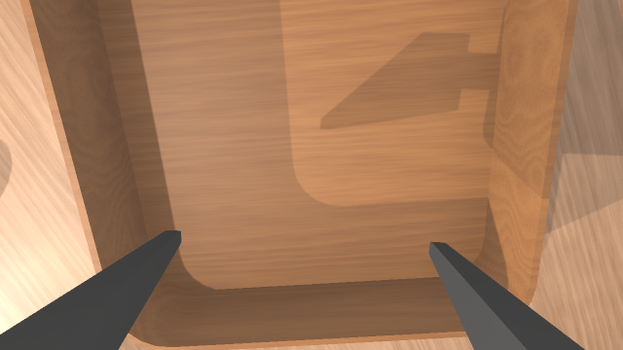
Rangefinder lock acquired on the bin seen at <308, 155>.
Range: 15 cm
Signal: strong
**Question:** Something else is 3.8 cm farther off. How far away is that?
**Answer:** 18.8 cm

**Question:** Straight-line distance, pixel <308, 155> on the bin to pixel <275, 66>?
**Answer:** approximately 3.7 cm

